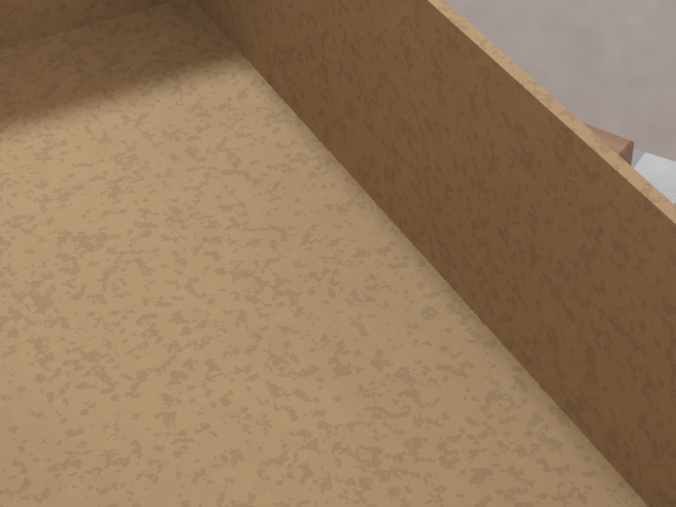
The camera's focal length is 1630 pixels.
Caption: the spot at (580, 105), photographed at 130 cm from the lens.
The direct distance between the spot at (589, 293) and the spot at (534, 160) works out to 6 cm.
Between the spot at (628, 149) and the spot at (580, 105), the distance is 53 cm.
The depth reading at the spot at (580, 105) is 130 cm.
